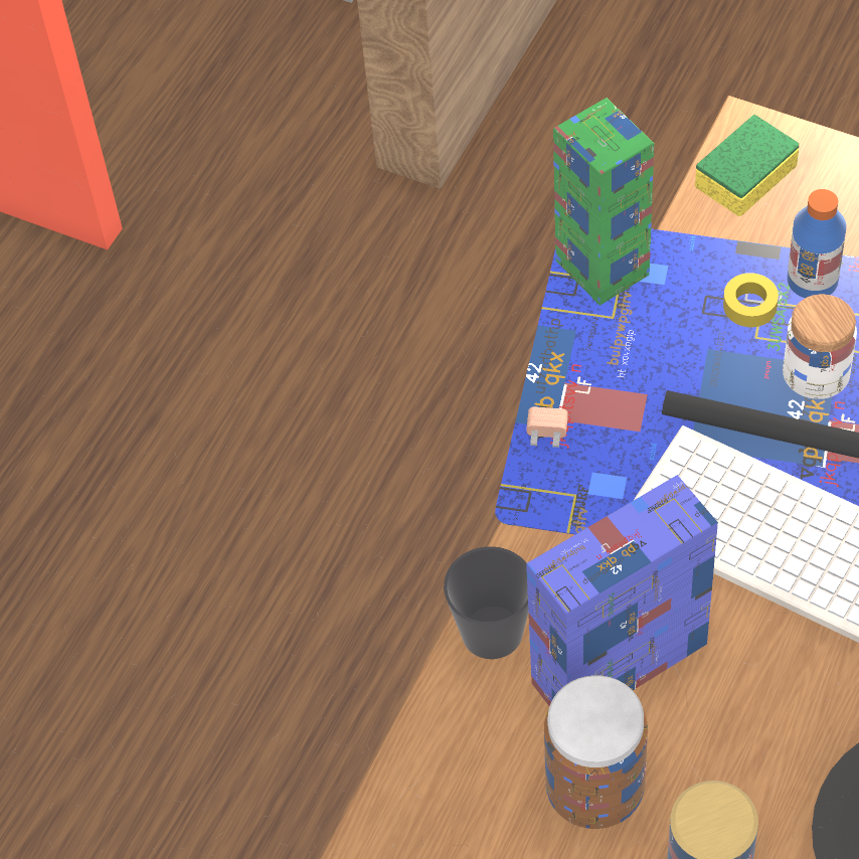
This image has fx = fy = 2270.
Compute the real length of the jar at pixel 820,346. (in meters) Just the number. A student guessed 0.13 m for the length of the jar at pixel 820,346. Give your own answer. 0.11
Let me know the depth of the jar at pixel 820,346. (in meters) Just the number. 2.2
